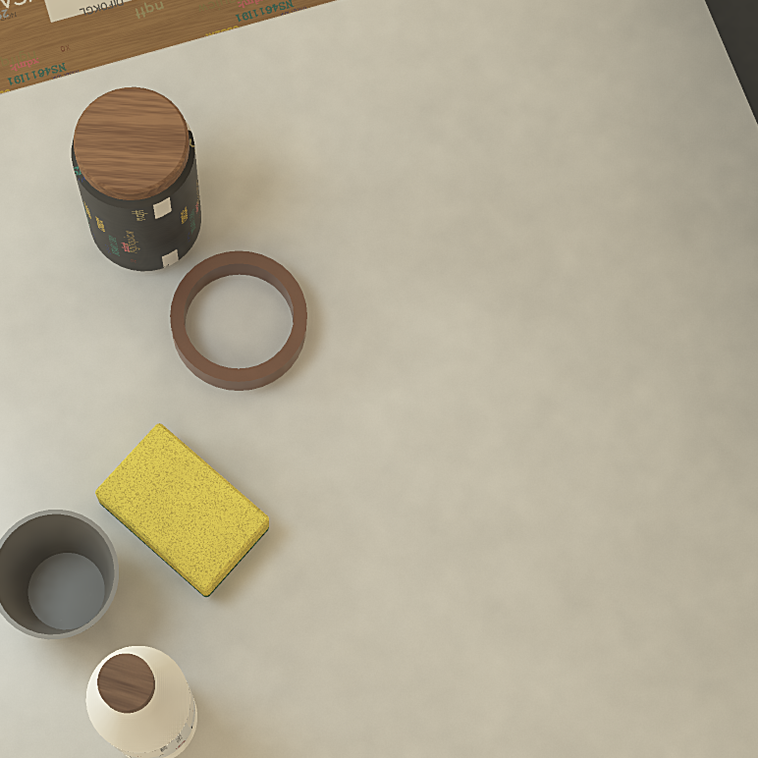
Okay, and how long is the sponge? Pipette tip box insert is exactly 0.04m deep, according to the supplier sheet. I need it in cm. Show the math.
Distance from the camera ≈ 115.3 cm
Endpoints: (126, 458), (240, 560)
Span in pixels = √((240 − 126)² + (560 − 458)²) = 153 px
Focal length ≈ 1740 px
True span = distance from the camera × span in pixels ÷ focal length = 115.3 × 153 ÷ 1740 = 10.1 cm
